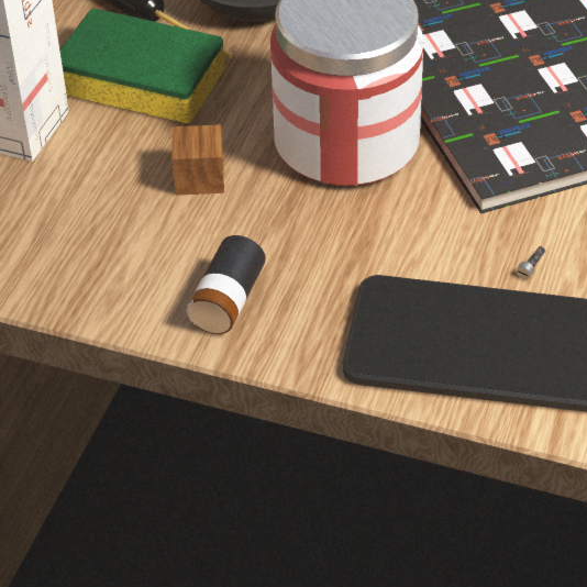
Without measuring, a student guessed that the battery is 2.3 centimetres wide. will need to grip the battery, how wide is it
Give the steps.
Depth ≈ 88.6 cm
Opposite edges: (204, 273), (248, 295)
Size in pixels = sqrt((248 - 204)^2 + (295 - 273)^2) = 49 px
Focal length ≈ 1690 px
Actual size = depth * size in pixels / focal length = 88.6 * 49 / 1690 = 2.6 cm
